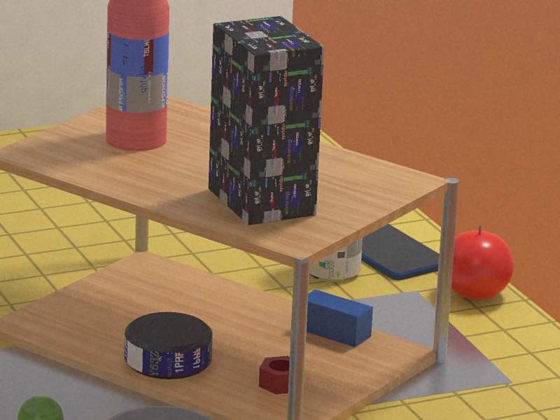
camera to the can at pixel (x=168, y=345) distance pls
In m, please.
That's 2.47 metres.
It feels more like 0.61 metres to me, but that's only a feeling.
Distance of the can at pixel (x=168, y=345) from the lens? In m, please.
Its depth is about 2.47 metres.
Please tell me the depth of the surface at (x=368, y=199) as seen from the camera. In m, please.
That's 2.44 metres.
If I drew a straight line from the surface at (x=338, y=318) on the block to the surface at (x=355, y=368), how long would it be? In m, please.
About 0.06 metres apart.
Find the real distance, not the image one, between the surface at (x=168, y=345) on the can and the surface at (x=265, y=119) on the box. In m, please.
My estimate is 0.27 metres.
